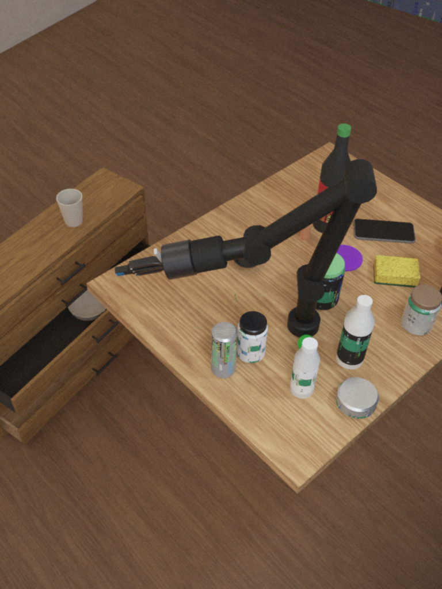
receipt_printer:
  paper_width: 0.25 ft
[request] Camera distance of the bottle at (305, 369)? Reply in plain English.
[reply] Roughly 4.4 ft.
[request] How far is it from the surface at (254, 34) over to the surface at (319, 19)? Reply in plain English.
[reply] About 1.6 ft.
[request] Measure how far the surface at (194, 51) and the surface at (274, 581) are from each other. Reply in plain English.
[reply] It comes to 10.5 ft.
